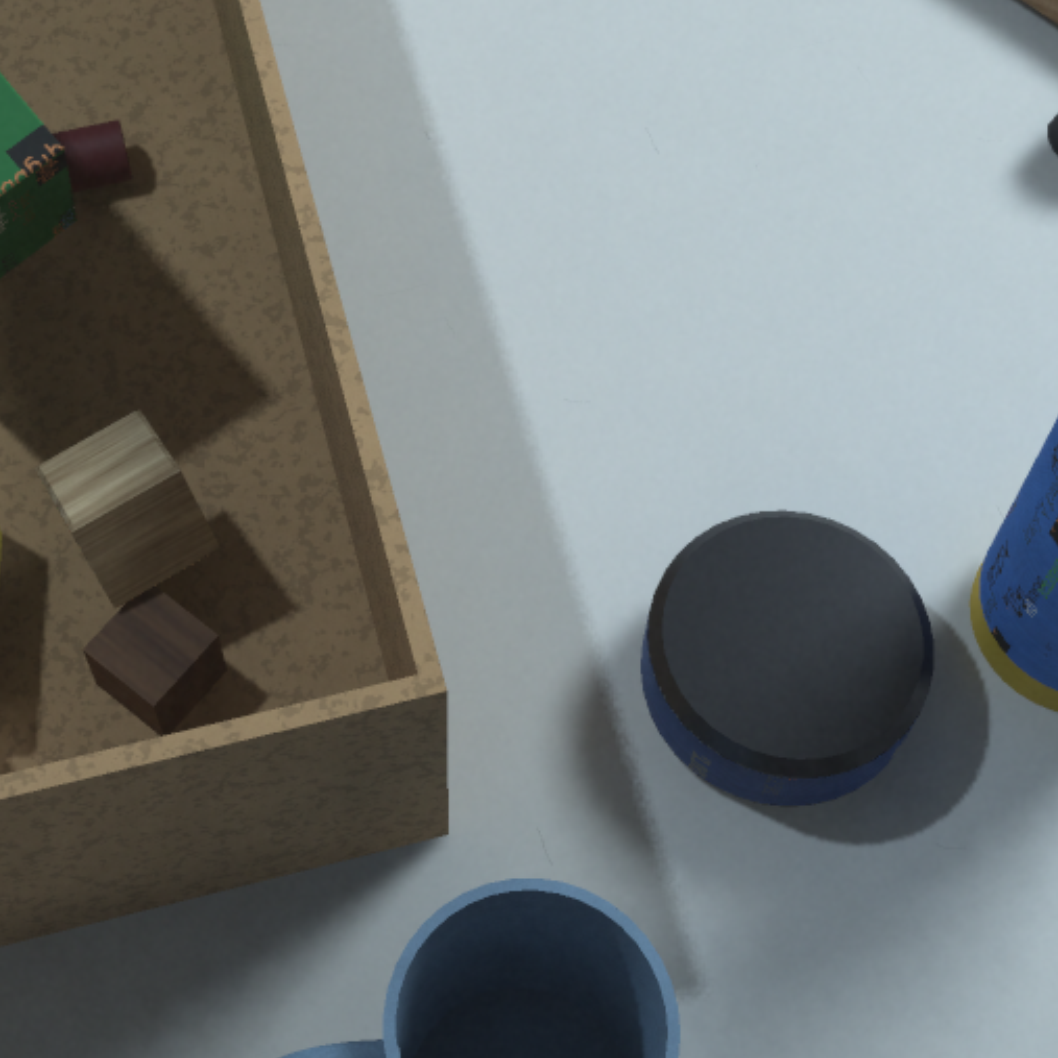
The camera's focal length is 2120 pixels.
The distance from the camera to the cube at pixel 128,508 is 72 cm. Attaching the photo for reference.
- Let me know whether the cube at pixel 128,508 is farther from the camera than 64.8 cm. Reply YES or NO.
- YES.
